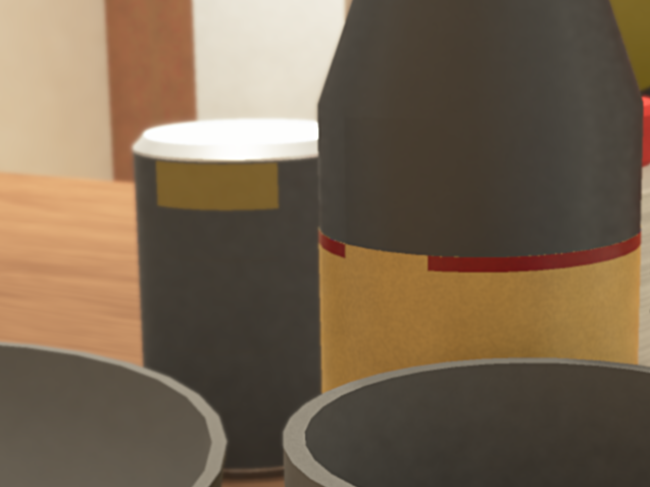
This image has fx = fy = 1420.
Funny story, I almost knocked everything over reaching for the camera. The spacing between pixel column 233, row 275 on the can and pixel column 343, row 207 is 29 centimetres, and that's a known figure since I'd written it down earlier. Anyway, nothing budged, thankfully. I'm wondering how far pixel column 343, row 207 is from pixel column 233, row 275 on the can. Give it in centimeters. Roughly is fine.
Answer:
I get 29 centimetres.
